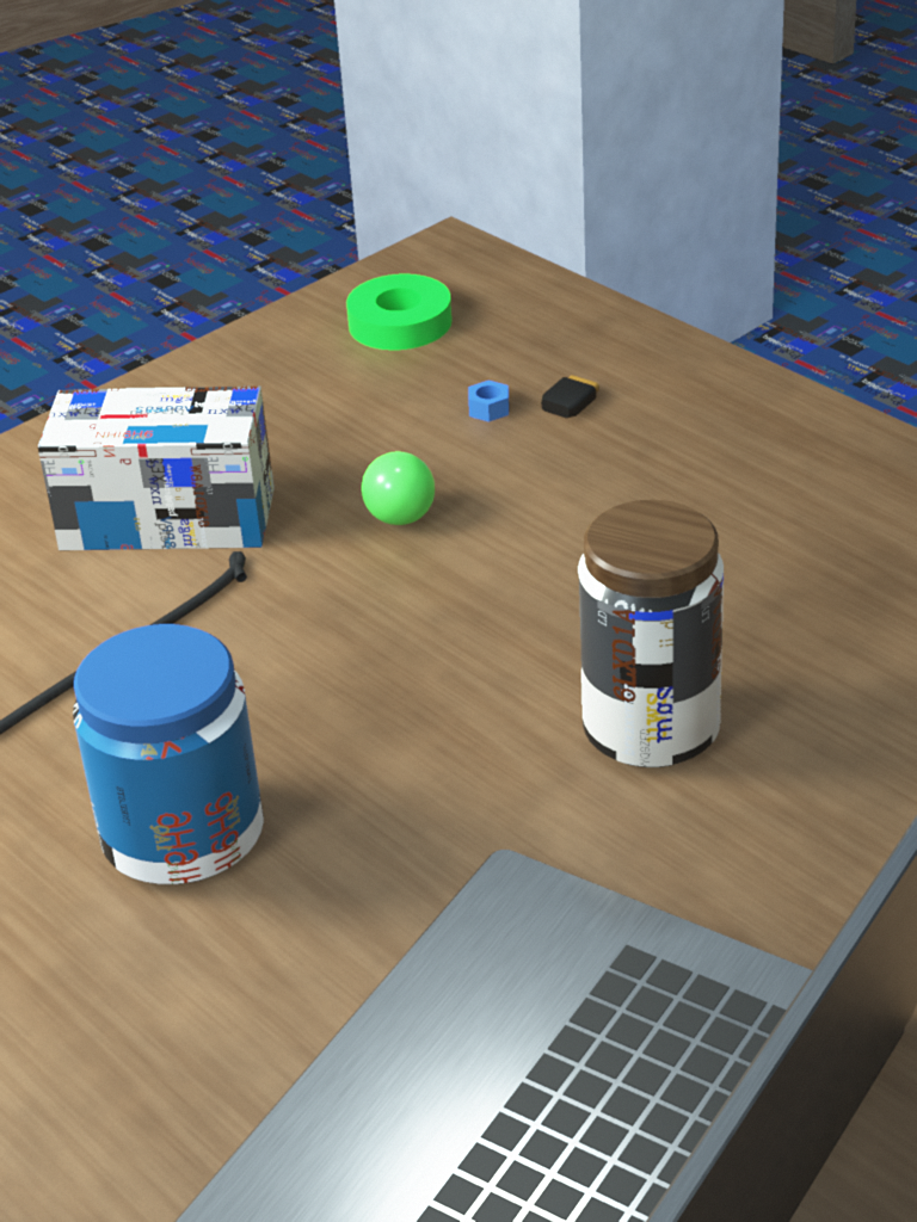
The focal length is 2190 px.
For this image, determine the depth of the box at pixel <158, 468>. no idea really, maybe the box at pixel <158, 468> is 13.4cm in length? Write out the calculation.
Actual size ≈ 13.7 cm
Endpoints: (43, 471), (270, 466)
Size in pixels = √((270 - 43)² + (471 - 466)²) = 227 px
Depth = focal length × actual size / size in pixels = 2190 × 13.7 / 227 = 132.2 cm
